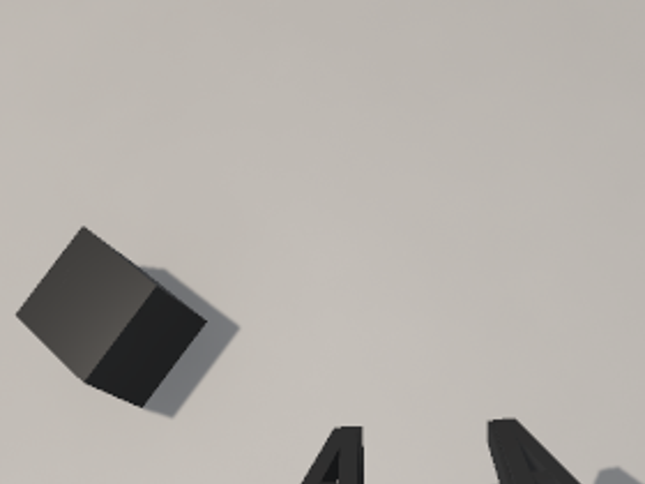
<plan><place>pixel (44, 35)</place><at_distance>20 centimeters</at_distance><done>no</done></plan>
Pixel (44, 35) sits 29.7 centimeters from the camera.
